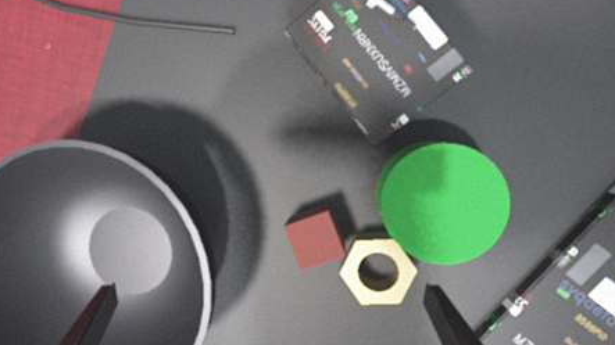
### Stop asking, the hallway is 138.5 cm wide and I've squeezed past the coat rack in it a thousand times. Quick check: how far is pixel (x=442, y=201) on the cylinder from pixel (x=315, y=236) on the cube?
6.1 cm

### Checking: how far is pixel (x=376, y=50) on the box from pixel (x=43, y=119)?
Somewhere around 20 cm.

